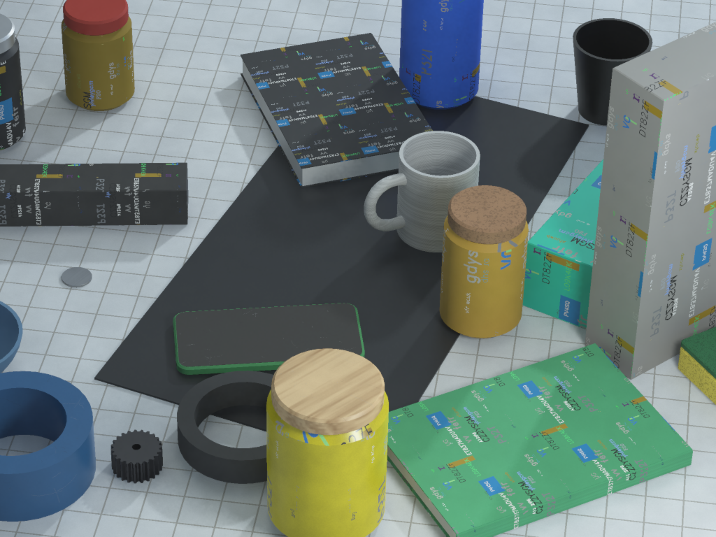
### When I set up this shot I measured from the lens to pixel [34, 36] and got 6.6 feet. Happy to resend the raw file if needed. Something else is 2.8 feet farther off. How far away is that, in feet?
9.4 feet

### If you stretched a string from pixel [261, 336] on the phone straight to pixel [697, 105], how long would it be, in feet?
Roughly 1.2 feet

